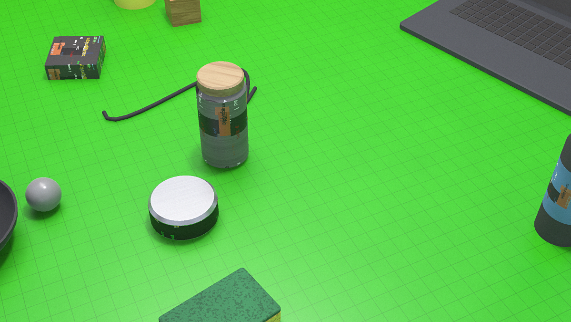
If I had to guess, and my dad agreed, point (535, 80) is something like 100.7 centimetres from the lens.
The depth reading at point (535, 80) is 106.2 centimetres.
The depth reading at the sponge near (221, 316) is 72.1 centimetres.
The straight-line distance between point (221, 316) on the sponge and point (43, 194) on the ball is 28.2 centimetres.
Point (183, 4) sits 116 centimetres from the camera.
